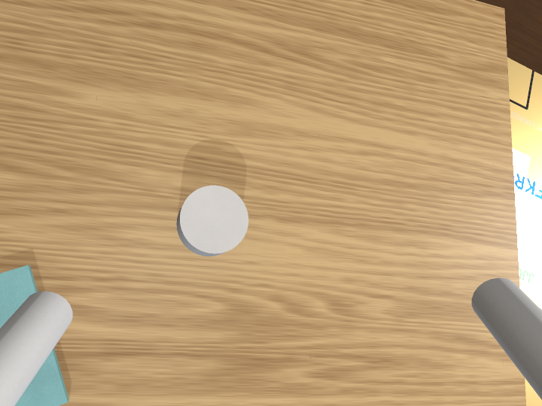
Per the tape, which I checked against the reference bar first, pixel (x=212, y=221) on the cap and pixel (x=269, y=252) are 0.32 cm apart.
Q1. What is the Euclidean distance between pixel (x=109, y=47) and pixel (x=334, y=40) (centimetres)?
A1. 17.1 cm.

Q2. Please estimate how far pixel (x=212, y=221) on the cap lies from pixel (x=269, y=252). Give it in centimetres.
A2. I think there's been a mix-up: it looks like 5.2 cm, not 0.32 cm.

